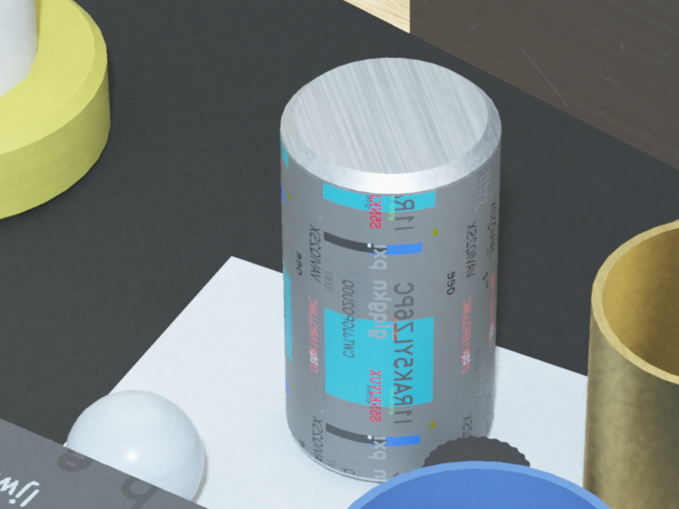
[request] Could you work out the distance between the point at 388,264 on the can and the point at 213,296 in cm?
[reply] 14.4 cm.
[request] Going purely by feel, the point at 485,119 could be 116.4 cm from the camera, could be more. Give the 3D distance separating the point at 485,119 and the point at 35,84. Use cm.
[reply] 22.1 cm.
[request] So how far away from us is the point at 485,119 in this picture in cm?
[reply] 111.5 cm.
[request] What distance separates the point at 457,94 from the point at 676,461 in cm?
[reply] 14.3 cm.
